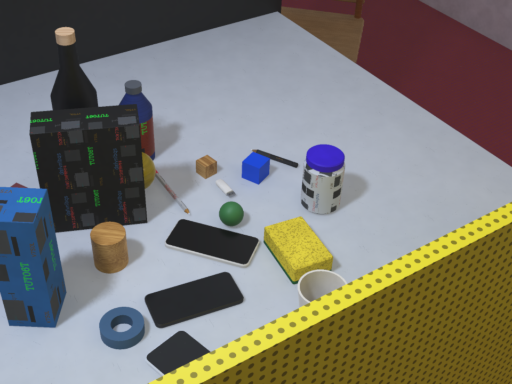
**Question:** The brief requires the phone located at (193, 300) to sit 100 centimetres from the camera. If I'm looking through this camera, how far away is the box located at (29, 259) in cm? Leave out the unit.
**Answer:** 98.2

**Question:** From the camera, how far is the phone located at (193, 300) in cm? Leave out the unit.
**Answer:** 111.2

